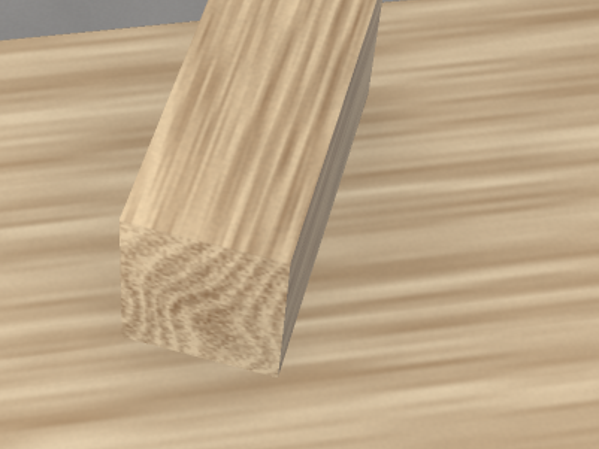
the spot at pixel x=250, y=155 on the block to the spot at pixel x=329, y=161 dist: 0.014 metres.
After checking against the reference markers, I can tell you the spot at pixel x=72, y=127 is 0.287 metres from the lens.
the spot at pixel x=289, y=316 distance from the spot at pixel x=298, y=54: 0.038 metres.
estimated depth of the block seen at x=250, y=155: 0.249 metres.
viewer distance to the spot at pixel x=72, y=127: 0.287 metres.
